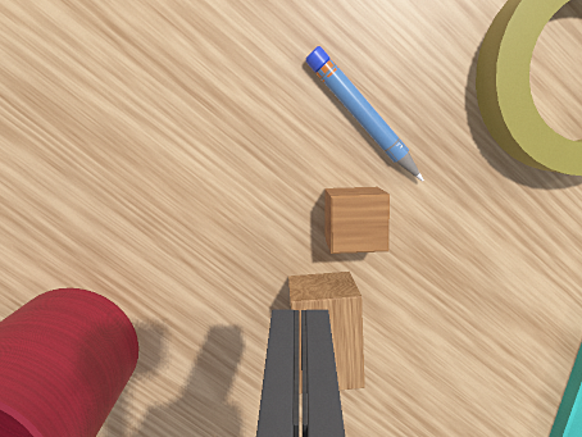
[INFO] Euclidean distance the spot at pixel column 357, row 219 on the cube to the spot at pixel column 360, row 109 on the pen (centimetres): 6
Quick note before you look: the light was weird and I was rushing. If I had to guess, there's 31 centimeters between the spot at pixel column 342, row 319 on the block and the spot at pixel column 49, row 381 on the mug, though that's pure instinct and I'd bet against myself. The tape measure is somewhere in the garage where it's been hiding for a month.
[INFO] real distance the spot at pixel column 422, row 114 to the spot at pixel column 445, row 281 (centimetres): 10
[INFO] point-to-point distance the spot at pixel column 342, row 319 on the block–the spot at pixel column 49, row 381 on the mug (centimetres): 14
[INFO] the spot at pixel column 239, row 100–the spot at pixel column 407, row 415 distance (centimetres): 22
